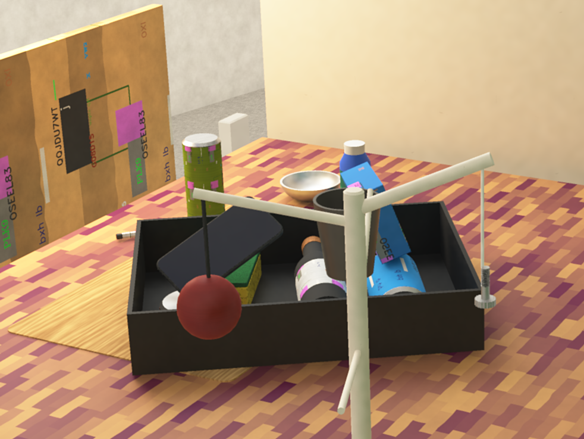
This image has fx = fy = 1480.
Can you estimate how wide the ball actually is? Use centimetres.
6 centimetres, roughly.
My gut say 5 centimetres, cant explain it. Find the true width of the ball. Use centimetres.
Roughly 6 centimetres.
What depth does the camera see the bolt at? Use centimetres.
The depth is 131 centimetres.
